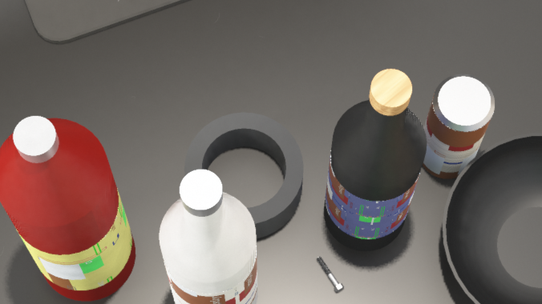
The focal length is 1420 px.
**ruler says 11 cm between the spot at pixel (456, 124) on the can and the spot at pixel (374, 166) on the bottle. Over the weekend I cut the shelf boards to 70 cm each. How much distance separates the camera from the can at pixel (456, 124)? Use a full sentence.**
The range from the camera to the can at pixel (456, 124) is 106 cm.

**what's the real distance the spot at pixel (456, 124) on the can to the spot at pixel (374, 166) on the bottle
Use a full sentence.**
Going straight from the spot at pixel (456, 124) on the can to the spot at pixel (374, 166) on the bottle covers 11 cm.

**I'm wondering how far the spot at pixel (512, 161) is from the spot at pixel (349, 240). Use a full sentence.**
The spot at pixel (349, 240) and the spot at pixel (512, 161) are 15 cm apart.

